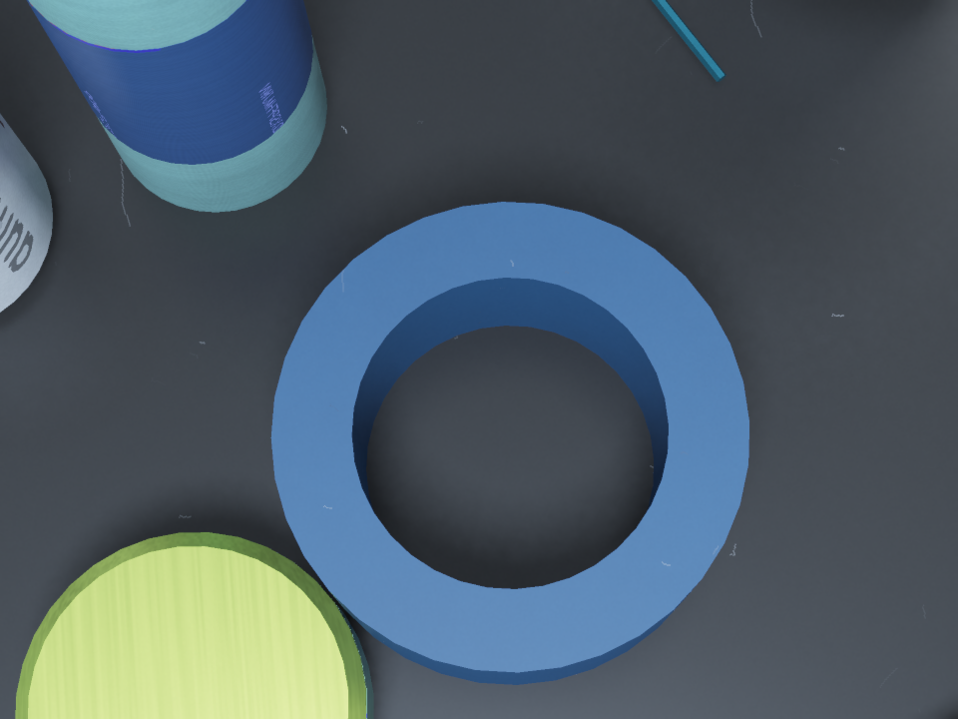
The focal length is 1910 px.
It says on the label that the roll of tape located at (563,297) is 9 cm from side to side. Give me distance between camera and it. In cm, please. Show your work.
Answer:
Actual span ~ 9.0 cm (your figure)
Opposite edges: (335, 278), (684, 598)
Span in pixels = sqrt((684 - 335)**2 + (598 - 278)**2) = 473 px
Depth = focal length * actual span / span in pixels = 1910 * 9.0 / 473 = 36.3 cm
